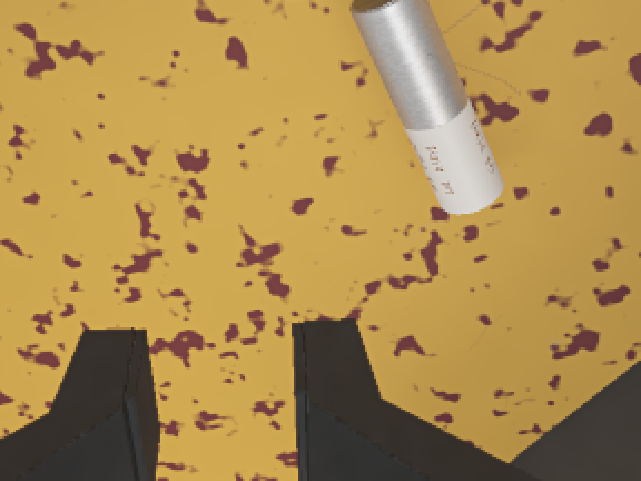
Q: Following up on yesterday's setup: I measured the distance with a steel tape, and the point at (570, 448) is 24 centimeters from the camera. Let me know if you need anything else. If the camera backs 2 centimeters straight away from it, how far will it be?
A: 26 centimeters
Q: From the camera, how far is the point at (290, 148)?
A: 20.1 centimeters
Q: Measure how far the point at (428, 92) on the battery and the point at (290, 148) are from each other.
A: 4 centimeters
